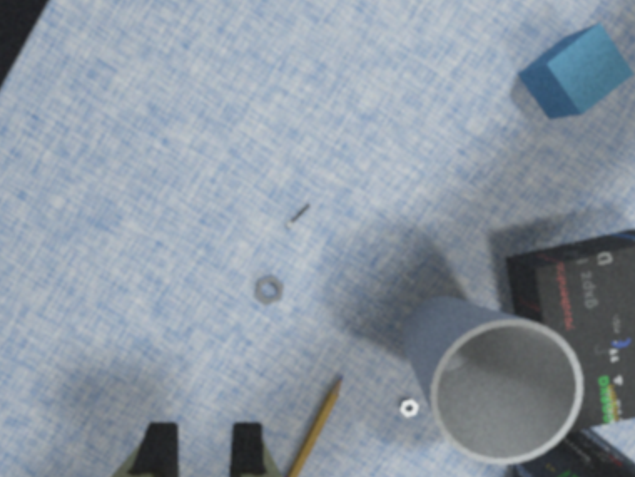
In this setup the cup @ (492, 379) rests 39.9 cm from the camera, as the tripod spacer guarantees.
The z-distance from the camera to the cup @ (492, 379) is 39.9 cm.
